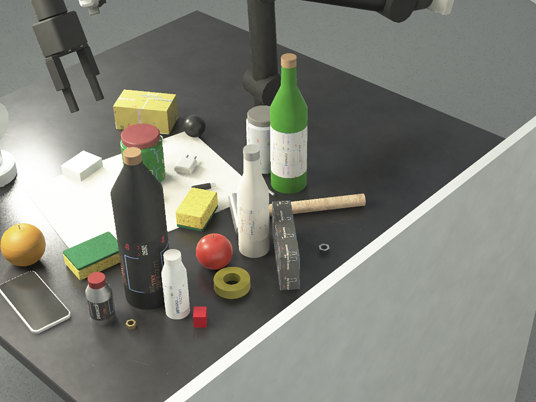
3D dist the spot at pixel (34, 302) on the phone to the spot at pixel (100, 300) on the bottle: 0.15 m
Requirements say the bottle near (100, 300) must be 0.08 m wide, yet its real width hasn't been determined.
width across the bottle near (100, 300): 0.04 m
